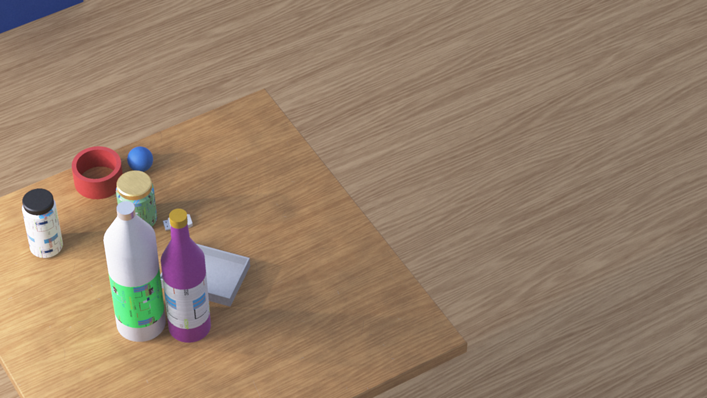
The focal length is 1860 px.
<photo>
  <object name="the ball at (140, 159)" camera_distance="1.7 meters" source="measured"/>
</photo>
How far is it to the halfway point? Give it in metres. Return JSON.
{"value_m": 0.85}

